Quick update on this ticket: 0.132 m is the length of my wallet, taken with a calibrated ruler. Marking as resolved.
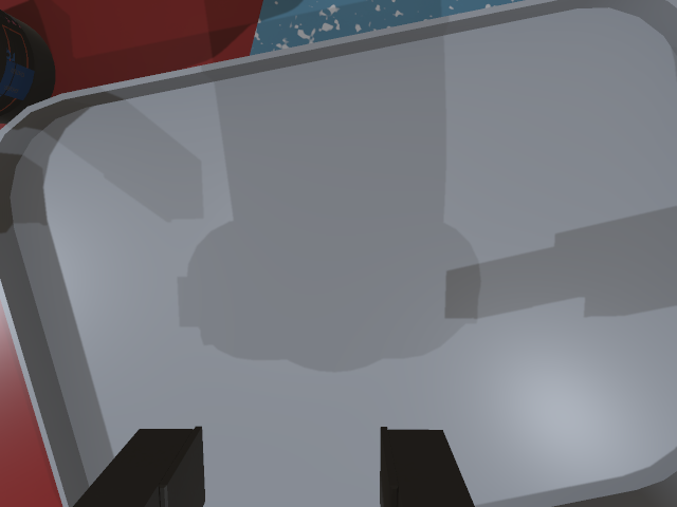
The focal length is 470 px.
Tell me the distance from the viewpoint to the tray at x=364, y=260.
0.214 m
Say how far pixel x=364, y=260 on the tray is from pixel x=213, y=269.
0.069 m
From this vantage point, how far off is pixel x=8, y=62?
0.175 m
